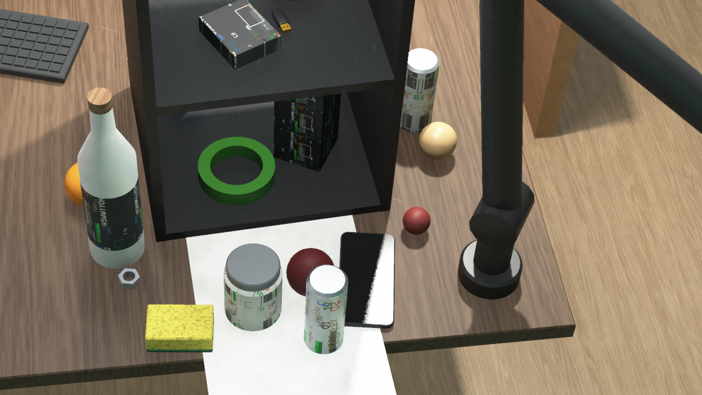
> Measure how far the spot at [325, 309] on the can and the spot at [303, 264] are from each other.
About 0.11 metres.
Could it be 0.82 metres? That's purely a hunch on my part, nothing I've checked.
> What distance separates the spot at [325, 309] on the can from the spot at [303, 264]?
They're about 0.11 metres apart.
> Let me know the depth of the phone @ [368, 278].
The camera is 1.92 metres from the phone @ [368, 278].
